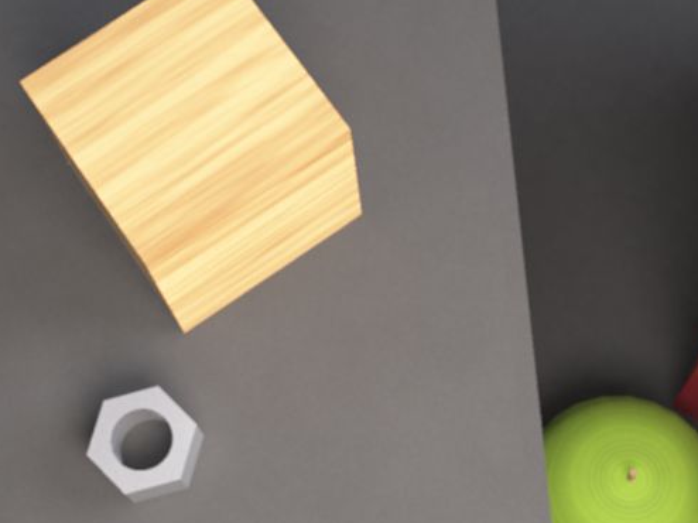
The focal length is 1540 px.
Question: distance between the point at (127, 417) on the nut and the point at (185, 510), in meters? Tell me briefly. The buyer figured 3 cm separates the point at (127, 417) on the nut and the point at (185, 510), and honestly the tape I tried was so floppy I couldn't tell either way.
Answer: Just about 0.022 m.

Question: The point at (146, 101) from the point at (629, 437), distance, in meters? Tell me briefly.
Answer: ~0.328 m

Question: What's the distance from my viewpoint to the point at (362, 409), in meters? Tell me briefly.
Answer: Approximately 0.31 m.

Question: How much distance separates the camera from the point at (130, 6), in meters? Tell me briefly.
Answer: 0.342 m from the camera.

